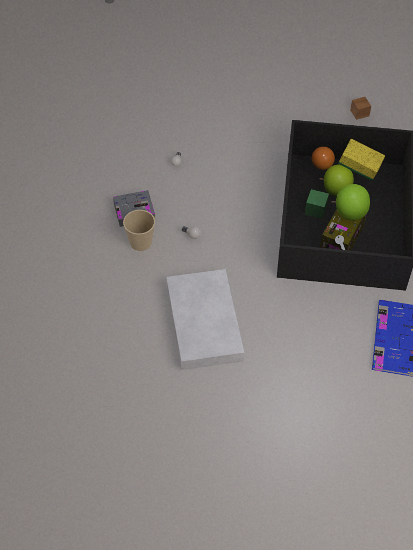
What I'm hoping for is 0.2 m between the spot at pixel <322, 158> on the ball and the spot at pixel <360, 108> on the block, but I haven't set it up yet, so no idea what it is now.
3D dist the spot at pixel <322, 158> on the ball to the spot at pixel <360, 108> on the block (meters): 0.3
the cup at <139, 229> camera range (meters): 2.3
